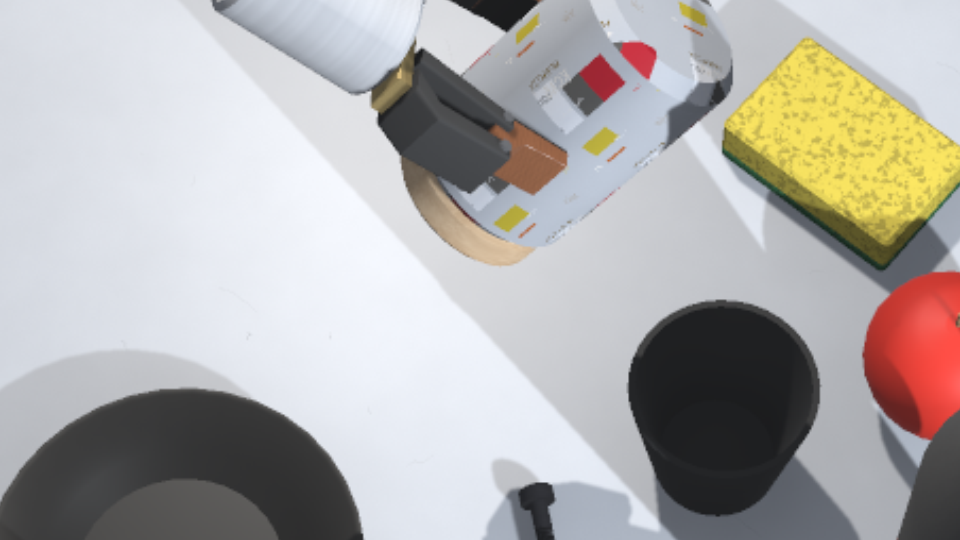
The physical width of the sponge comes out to 7 centimeters.
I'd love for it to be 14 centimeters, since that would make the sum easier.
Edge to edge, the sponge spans 7 centimeters.
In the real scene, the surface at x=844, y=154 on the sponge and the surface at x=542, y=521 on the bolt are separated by 22 centimeters, point to point.
